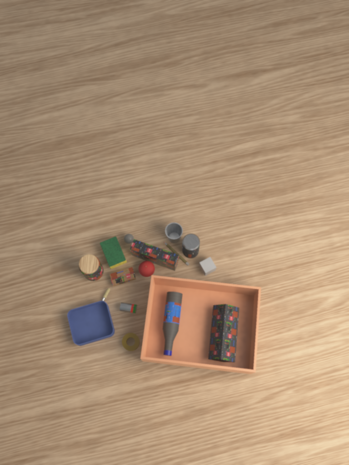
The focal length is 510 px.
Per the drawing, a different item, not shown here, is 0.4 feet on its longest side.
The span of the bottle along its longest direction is 0.8 feet.
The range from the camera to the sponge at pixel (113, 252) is 6.5 feet.
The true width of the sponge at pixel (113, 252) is 0.2 feet.
